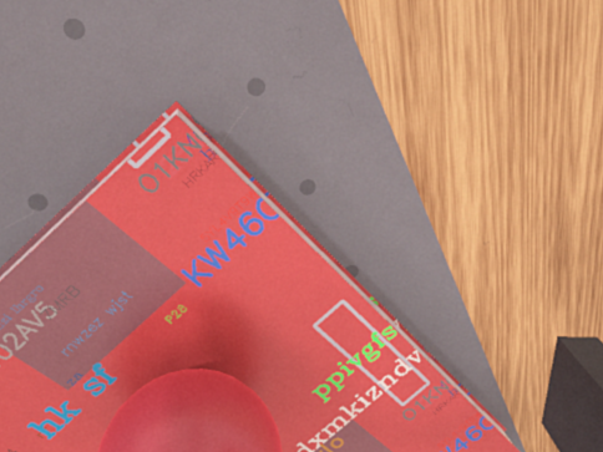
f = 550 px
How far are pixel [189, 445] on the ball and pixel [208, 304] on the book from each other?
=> They're about 1.9 inches apart.
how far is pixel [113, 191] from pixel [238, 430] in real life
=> Approximately 3.1 inches.
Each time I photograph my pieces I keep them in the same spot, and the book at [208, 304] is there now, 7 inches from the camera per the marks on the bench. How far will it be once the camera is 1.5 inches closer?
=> It works out to 5.5 inches.
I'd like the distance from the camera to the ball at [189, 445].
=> The depth is 5.7 inches.
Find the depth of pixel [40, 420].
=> 7.2 inches.
